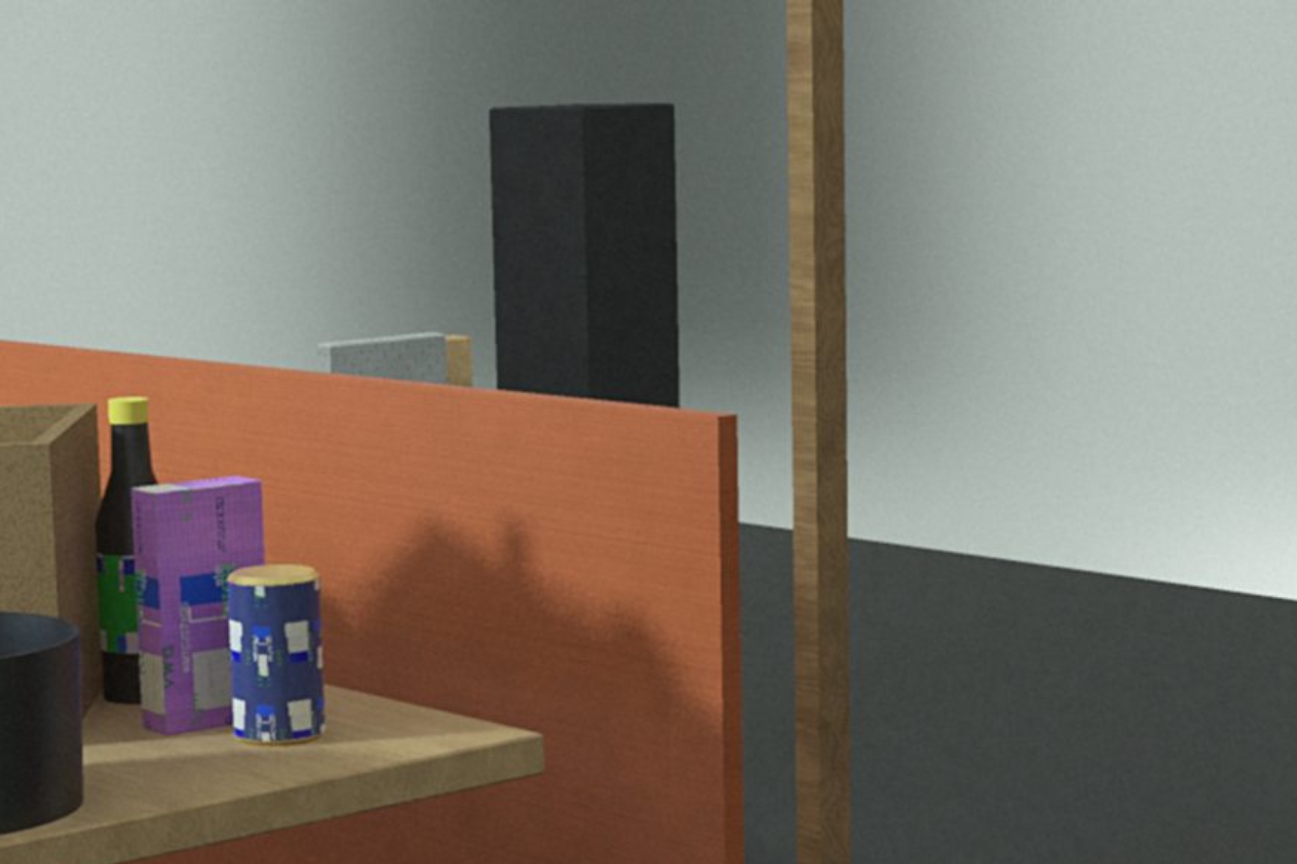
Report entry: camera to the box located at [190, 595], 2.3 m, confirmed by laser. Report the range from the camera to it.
2.3 m.
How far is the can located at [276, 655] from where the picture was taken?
2.24 m.
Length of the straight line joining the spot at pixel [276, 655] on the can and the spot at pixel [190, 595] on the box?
0.1 m.
